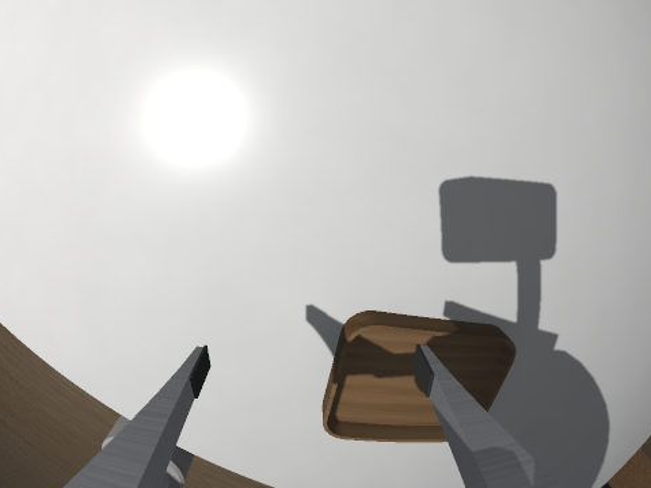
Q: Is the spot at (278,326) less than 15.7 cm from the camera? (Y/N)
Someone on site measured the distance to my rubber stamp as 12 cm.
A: N
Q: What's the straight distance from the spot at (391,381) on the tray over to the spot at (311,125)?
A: 18.6 cm
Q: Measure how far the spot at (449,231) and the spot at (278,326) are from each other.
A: 12.9 cm
